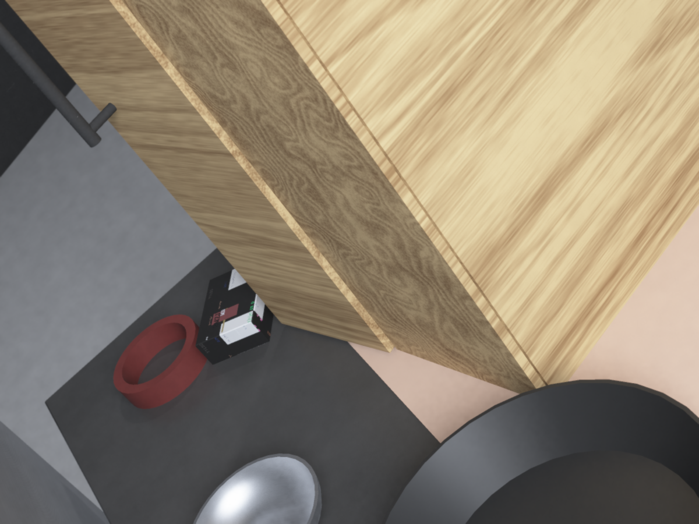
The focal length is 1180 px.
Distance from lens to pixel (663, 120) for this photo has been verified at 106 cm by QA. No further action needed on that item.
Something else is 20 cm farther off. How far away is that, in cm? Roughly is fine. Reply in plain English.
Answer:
It works out to 126 cm.
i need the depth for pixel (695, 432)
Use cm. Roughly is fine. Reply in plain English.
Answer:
87 cm from the camera.
